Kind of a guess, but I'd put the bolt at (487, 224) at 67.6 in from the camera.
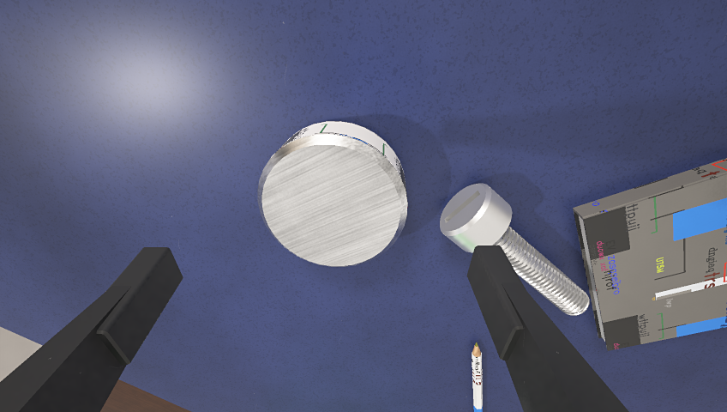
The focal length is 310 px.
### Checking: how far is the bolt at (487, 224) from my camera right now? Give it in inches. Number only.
6.5

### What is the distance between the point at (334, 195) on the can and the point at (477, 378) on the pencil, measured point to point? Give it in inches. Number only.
8.9

